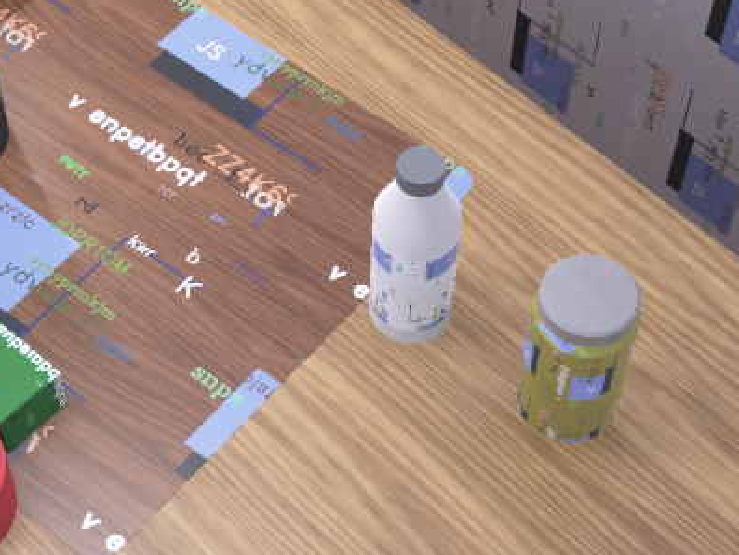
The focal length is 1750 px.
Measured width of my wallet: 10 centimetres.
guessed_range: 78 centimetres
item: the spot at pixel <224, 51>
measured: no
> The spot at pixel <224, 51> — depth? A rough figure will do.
The camera is 134 centimetres from the spot at pixel <224, 51>.
